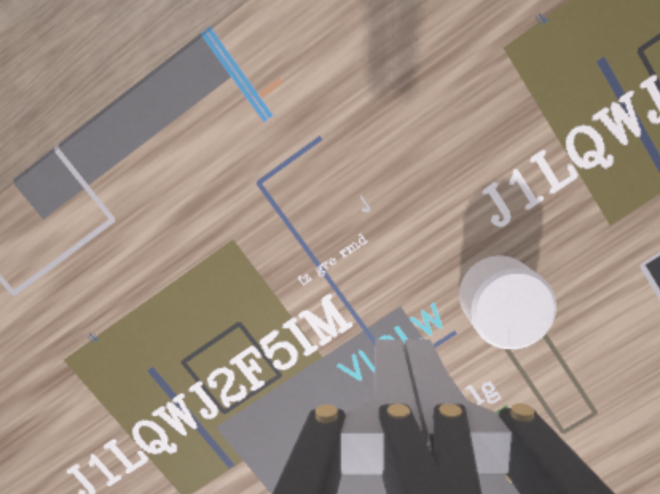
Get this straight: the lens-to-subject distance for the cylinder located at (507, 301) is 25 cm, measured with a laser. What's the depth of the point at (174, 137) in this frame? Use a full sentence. The point at (174, 137) sits 27.1 cm from the camera.
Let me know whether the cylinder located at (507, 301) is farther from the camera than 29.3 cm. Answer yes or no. No.
